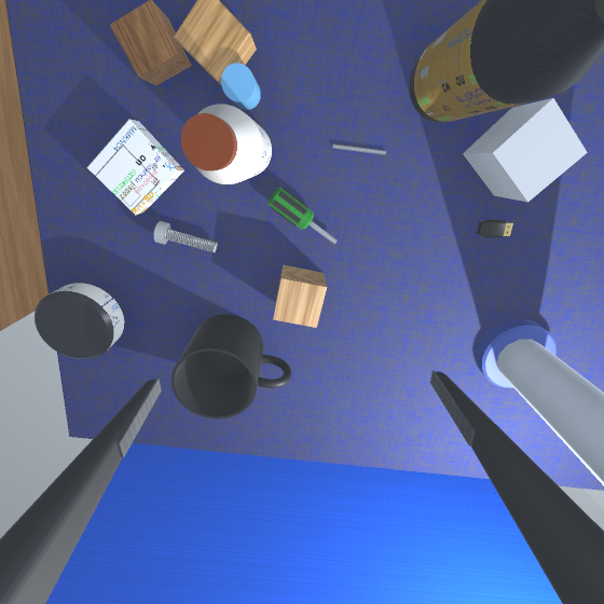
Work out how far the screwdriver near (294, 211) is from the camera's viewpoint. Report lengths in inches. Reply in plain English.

About 13.6in.

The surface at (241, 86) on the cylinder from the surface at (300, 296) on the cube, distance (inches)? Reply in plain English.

About 7.5in, straight-line.

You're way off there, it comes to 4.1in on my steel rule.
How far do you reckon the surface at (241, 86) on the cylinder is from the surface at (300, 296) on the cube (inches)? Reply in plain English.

4.1in

